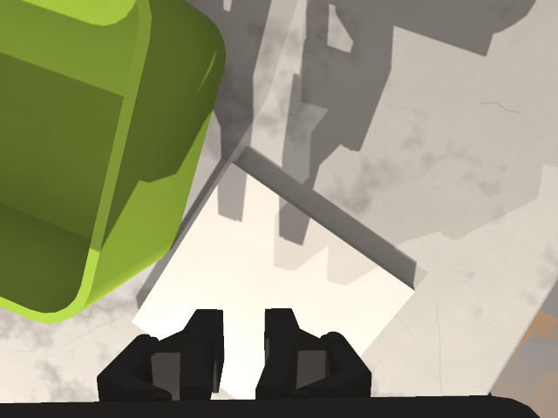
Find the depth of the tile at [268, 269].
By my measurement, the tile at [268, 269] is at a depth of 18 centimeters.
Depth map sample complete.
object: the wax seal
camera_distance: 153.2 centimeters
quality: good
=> Seen from the camera, the tile at [268, 269] lies at a depth of 18 centimeters.
